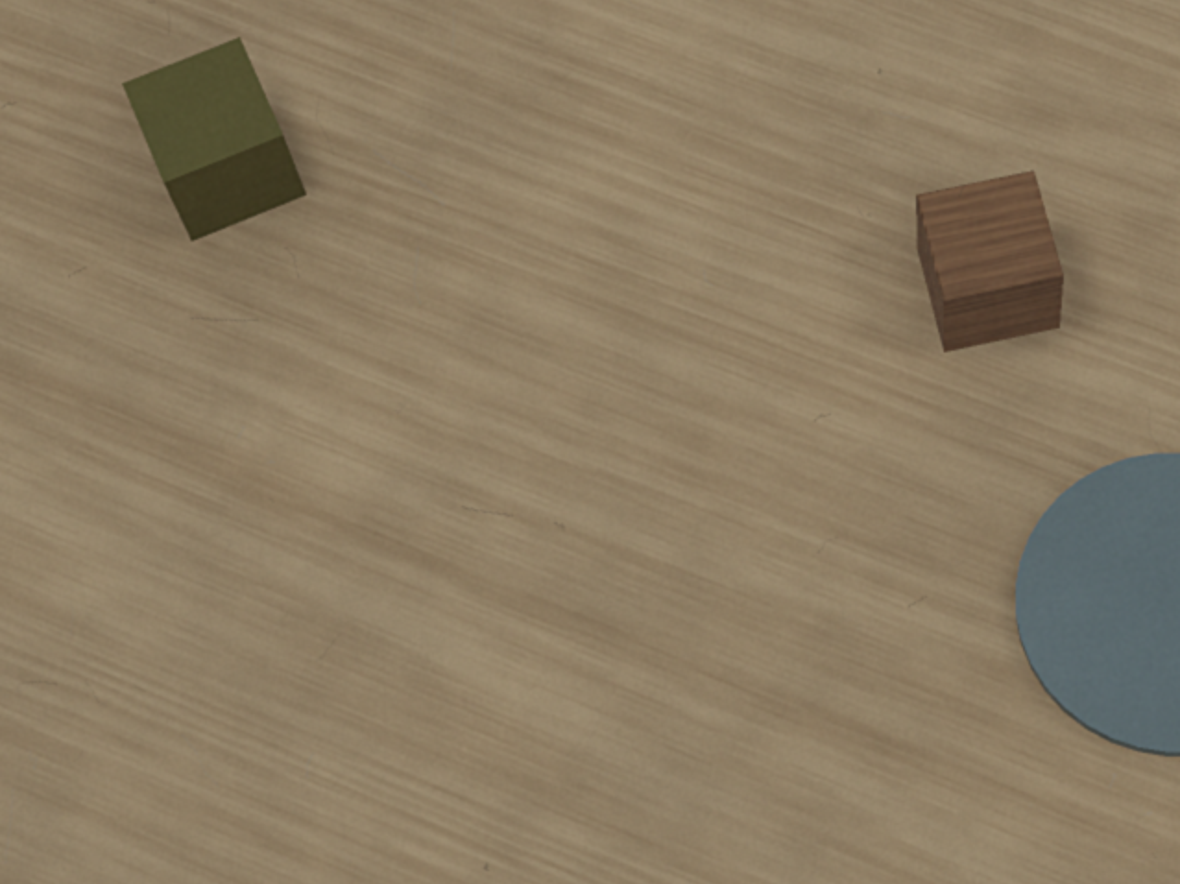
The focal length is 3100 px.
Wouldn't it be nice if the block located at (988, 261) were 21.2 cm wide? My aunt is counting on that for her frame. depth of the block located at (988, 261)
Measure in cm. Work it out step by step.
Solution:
True size ≈ 3.7 cm
Edges: (925, 274), (1055, 247)
Size in pixels = √((1055 − 925)² + (274 − 247)²) = 133 px
Depth = focal length × true size ÷ size in pixels = 3100 × 3.7 ÷ 133 = 86.2 cm
